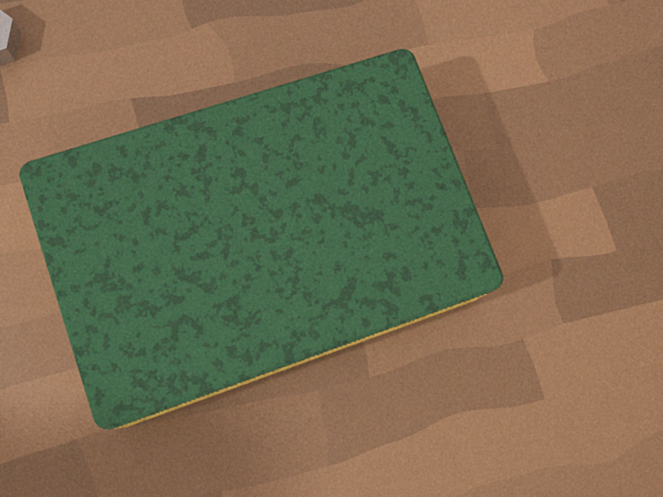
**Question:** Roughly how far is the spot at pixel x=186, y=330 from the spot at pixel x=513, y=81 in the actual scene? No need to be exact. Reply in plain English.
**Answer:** The Euclidean distance from the spot at pixel x=186, y=330 to the spot at pixel x=513, y=81 measures 13 centimeters.

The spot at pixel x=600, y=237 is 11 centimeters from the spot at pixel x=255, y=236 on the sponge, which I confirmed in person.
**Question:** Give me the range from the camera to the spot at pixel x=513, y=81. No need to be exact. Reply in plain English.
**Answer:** Seen from the camera, the spot at pixel x=513, y=81 lies at a depth of 25 centimeters.

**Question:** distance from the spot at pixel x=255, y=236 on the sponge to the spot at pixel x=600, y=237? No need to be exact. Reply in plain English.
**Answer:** In the real scene, the spot at pixel x=255, y=236 on the sponge and the spot at pixel x=600, y=237 are separated by 11 centimeters, point to point.

